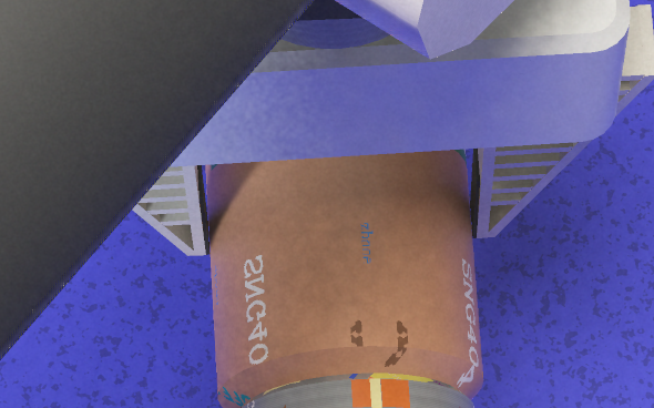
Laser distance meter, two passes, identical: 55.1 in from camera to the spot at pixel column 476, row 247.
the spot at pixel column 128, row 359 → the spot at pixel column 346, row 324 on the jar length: 9.3 in
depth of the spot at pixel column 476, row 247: 55.1 in
